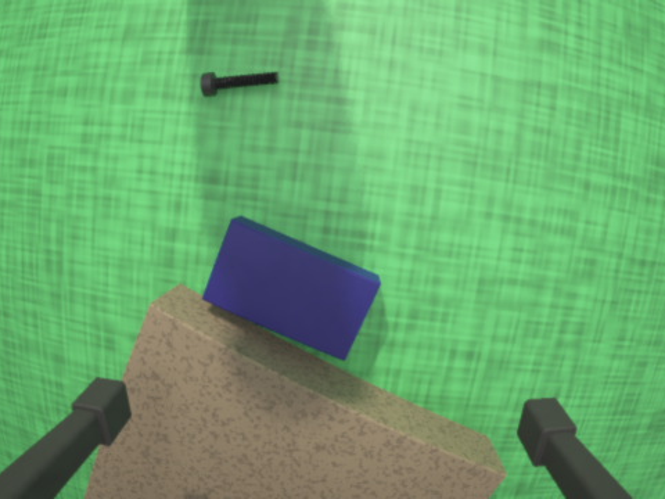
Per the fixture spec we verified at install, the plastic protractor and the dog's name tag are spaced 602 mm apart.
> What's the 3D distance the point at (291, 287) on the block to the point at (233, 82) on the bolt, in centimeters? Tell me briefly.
~7.8 cm
